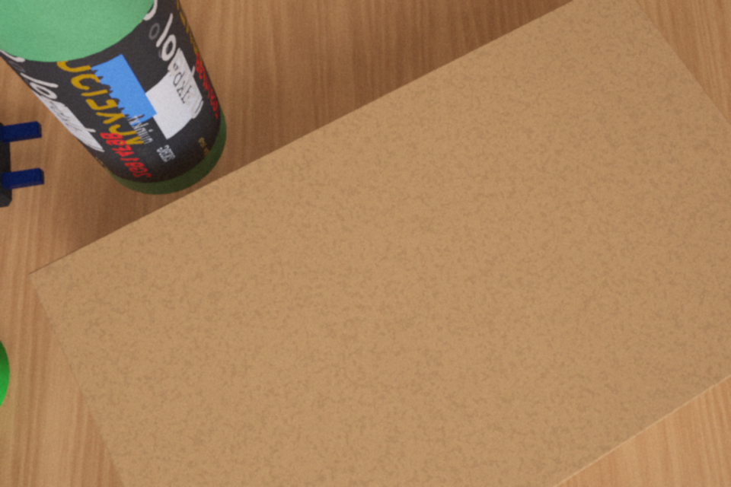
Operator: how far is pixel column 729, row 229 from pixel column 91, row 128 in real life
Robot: approx 231 millimetres
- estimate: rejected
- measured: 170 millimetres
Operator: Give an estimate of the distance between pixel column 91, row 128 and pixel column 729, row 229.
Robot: From what you told me, 170 millimetres.
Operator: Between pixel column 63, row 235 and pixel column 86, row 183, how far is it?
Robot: I get 19 millimetres.
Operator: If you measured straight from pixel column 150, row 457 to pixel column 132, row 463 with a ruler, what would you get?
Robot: I get 4 millimetres.
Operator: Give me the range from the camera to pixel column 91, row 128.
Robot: The camera is 173 millimetres from pixel column 91, row 128.
